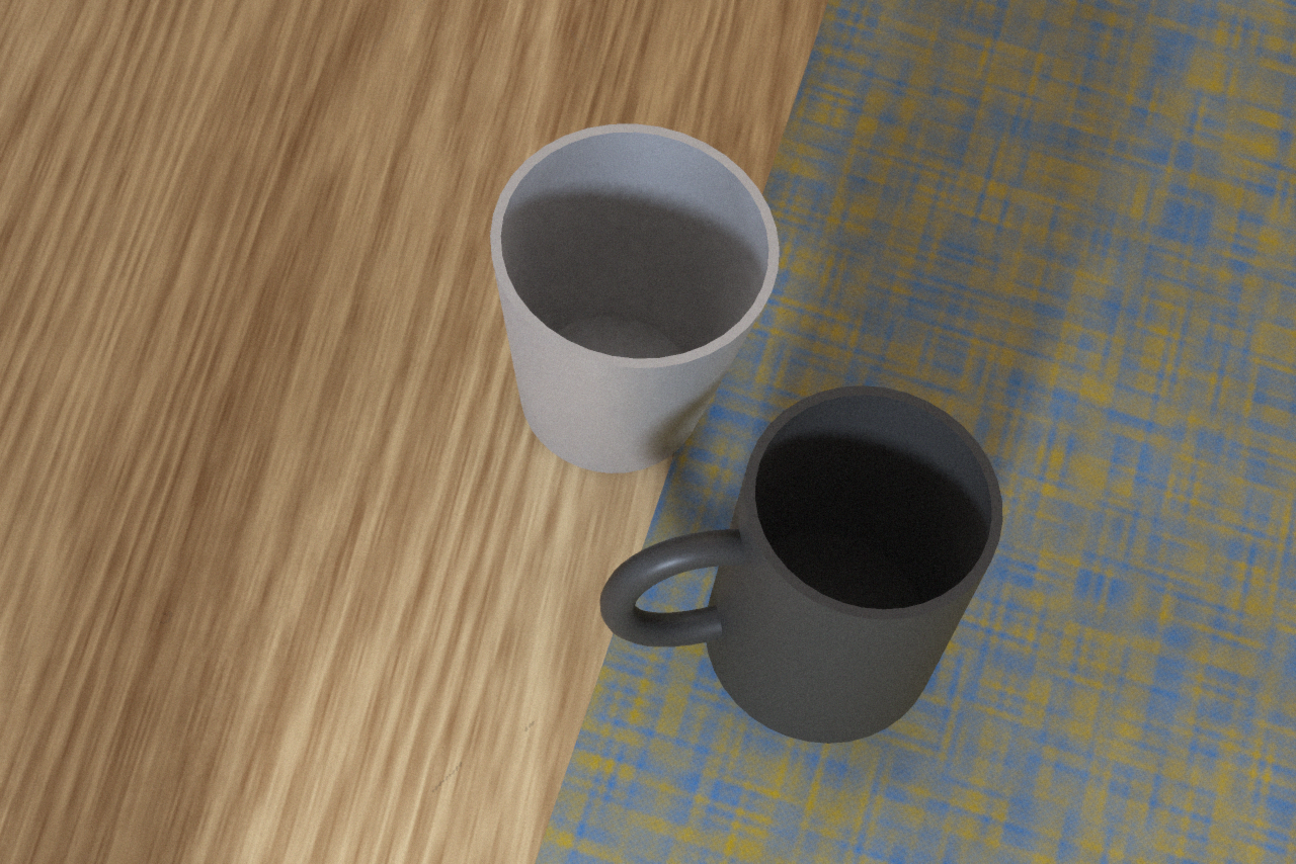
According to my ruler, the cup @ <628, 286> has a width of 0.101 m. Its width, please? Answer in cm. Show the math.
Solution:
Actual span ≈ 10.1 cm (your figure)
So the width is 10.1 cm.
